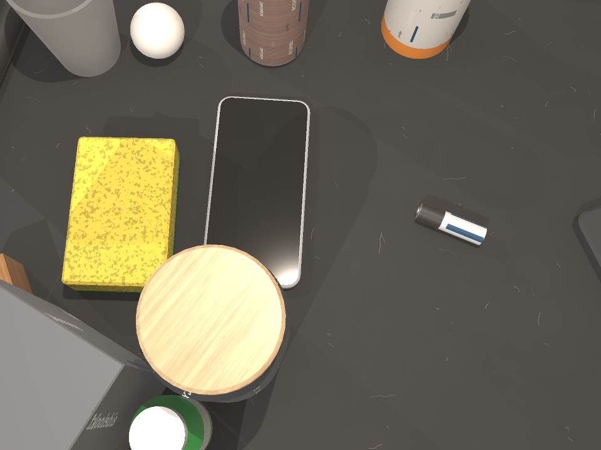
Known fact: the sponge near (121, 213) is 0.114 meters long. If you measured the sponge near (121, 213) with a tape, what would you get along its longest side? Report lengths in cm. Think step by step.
True size ≈ 11.4 cm (from the question)
No estimate is needed, so the answer is 11.4 cm.
